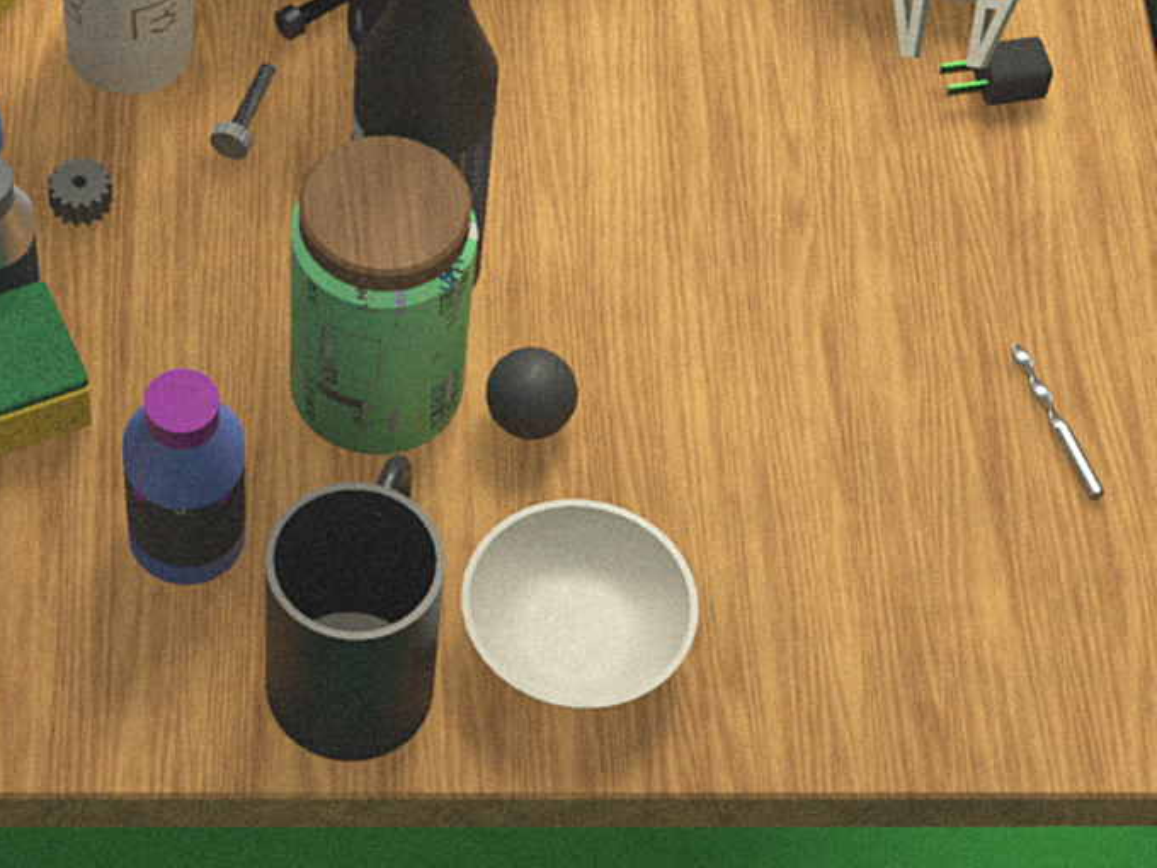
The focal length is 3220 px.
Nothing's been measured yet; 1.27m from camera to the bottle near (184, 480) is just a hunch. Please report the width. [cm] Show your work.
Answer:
Distance ≈ 129.5 cm
Opposite edges: (125, 477), (244, 477)
Span in the image = 244 - 125 = 119 px
Physical span = distance × span in the image / focal length = 129.5 × 119 / 3220 = 4.8 cm
